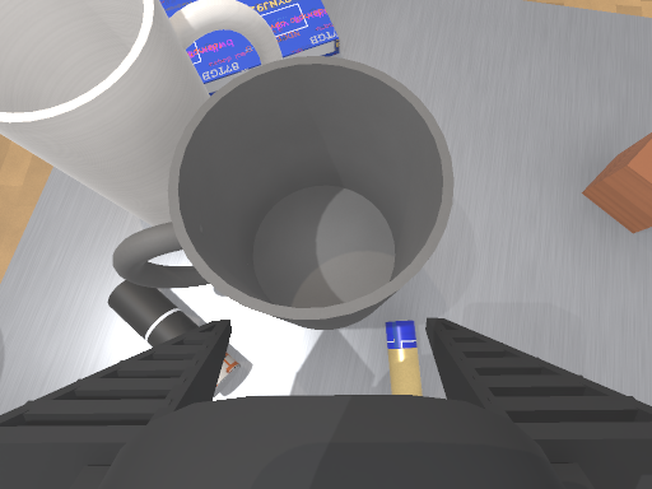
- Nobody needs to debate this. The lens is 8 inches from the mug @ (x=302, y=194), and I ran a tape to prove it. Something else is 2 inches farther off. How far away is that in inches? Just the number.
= 10
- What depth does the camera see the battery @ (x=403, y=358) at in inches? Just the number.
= 7
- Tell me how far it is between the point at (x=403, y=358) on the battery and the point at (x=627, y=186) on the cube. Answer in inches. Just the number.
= 5
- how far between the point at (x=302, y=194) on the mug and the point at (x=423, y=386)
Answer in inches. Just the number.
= 5
